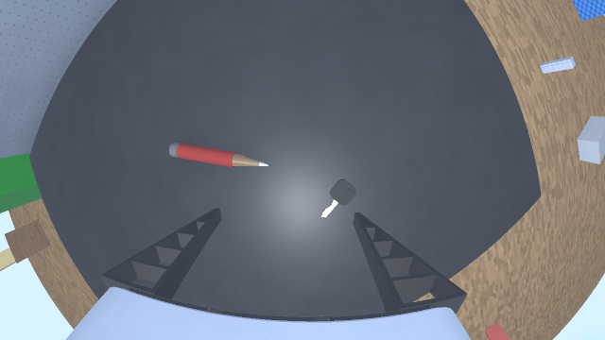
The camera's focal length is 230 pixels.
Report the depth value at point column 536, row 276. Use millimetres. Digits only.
1036

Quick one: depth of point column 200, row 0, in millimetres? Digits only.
232

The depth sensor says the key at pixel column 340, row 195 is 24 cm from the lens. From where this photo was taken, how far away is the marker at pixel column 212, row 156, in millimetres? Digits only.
227

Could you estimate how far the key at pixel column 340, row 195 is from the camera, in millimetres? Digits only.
240

